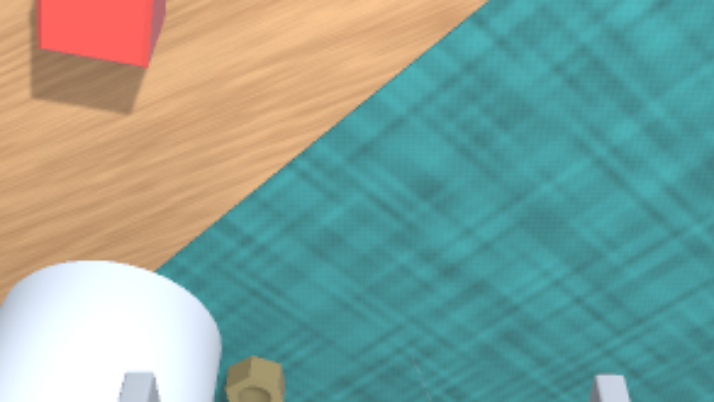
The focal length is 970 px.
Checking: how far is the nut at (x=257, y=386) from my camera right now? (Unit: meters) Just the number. 0.347
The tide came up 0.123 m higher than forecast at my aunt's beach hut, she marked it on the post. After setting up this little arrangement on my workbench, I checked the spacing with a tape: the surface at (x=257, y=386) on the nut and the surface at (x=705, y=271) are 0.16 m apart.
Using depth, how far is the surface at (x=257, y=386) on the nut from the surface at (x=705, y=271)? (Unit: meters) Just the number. 0.16
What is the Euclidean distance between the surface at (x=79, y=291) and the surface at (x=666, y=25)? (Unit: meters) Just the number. 0.197
